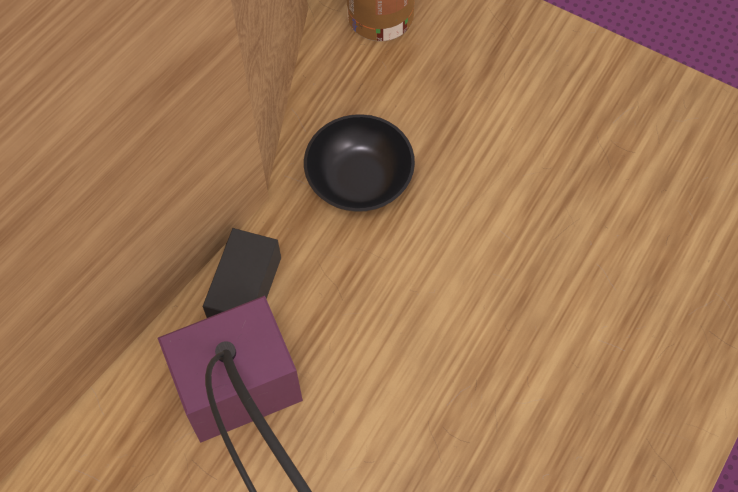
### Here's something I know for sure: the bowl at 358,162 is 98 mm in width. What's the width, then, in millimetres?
98 mm

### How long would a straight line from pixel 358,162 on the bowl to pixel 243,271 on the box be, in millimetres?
approximately 161 mm

